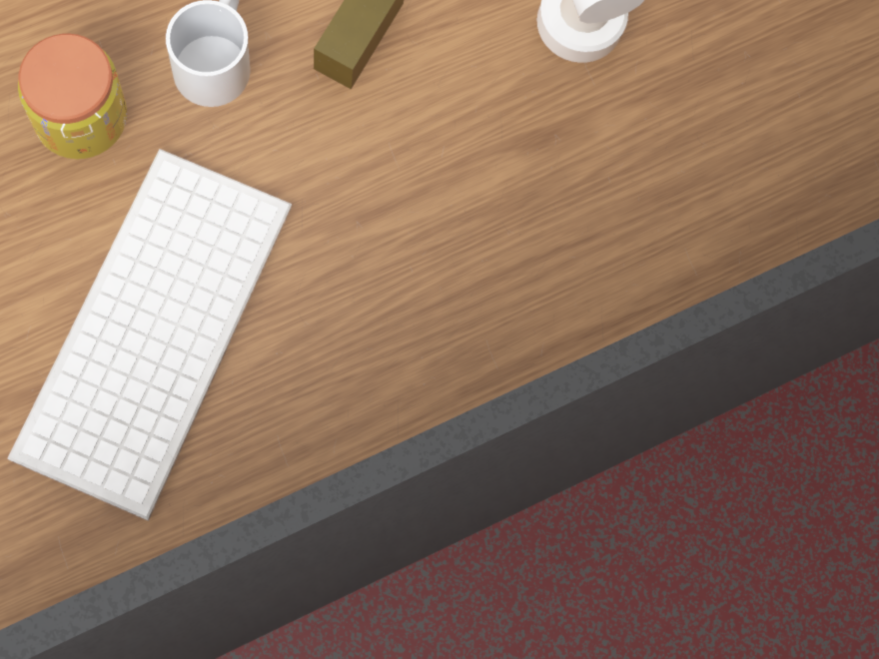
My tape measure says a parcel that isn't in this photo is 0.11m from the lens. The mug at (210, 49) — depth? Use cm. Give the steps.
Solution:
Physical size: about 7.2 cm
Endpoints: (168, 51), (246, 40)
Size in pixels = sqrt((246 - 168)^2 + (51 - 40)^2) = 79 px
Focal length: about 1640 px
Distance from the camera = focal length * physical size / size in pixels = 1640 * 7.2 / 79 = 149.5 cm
